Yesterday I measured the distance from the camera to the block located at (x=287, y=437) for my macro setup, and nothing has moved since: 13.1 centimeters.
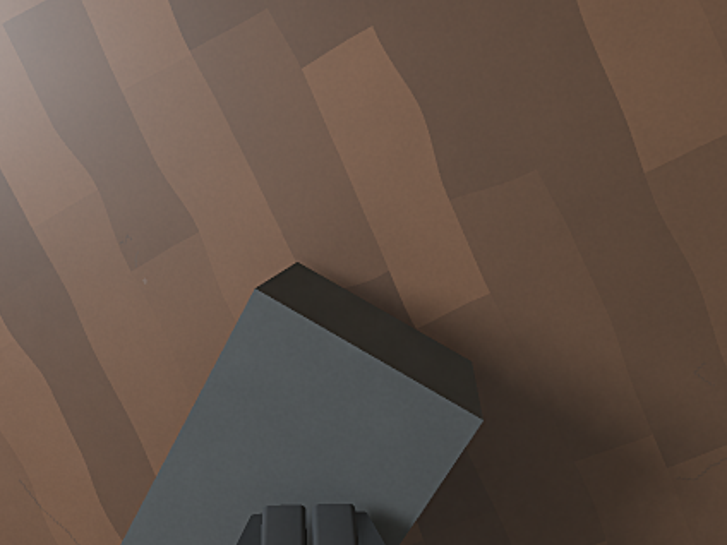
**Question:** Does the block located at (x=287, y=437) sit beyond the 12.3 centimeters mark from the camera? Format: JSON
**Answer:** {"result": true}

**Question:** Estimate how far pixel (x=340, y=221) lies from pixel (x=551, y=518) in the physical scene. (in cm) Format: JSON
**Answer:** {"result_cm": 9.2}

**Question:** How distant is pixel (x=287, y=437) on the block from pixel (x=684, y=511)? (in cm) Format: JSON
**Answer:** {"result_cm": 10.3}

